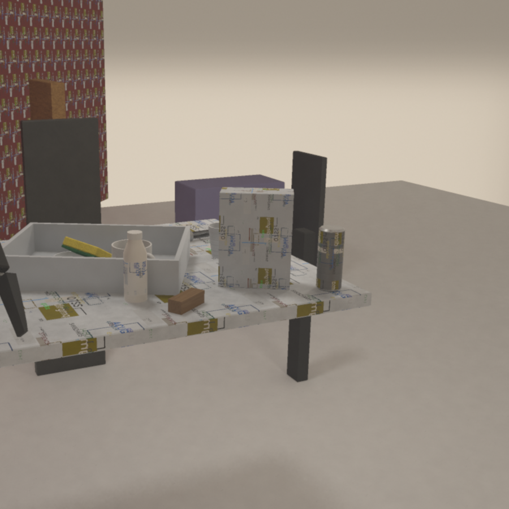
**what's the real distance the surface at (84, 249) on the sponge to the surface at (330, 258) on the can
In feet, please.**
~1.7 ft.

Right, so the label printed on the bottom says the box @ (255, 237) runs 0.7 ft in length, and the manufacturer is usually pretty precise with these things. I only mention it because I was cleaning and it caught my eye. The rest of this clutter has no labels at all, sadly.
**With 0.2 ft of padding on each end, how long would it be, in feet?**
1.1 ft.

